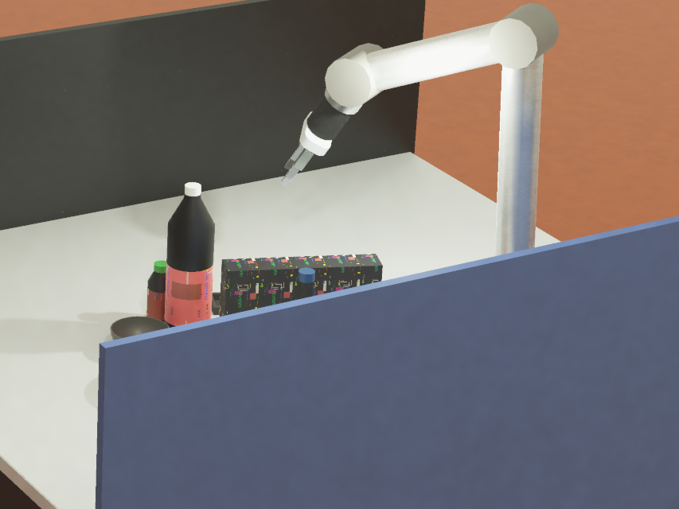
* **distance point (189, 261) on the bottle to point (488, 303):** 0.66 m.
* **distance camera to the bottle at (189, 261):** 5.12 m.
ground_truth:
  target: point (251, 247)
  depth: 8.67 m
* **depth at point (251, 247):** 8.67 m.
